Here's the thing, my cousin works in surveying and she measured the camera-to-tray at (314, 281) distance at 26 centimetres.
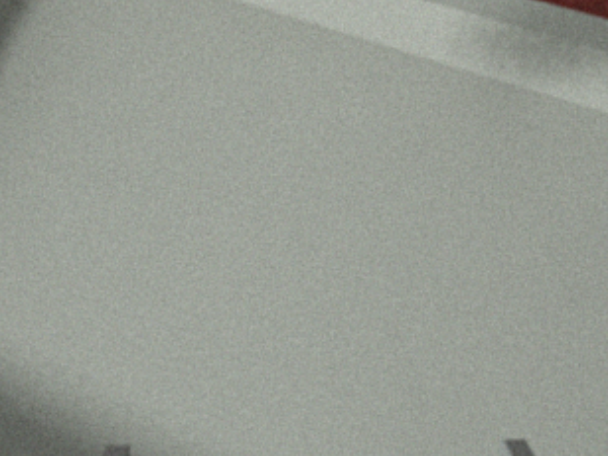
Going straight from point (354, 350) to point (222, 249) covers 5.5 centimetres.
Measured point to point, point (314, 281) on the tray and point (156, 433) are 7 centimetres apart.
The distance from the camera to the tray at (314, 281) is 26 centimetres.
